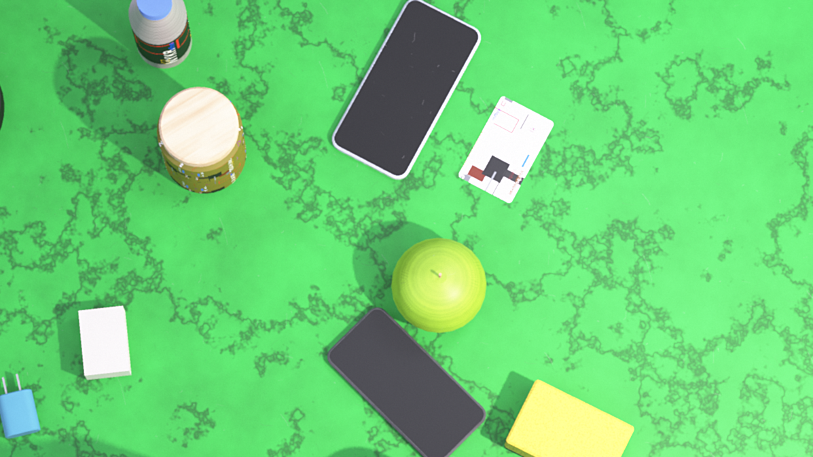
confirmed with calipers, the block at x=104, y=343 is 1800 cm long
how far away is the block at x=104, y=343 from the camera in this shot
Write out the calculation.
1800 cm can't be right, so I'll go by the picture.
True size ≈ 6.2 cm
Edges: (101, 308), (108, 377)
Size in the image = sqrt((108 - 101)^2 + (377 - 308)^2) = 69 px
Focal length ≈ 2880 px
Distance from the camera = focal length * true size / size in the image = 2880 * 6.2 / 69 = 258.8 cm
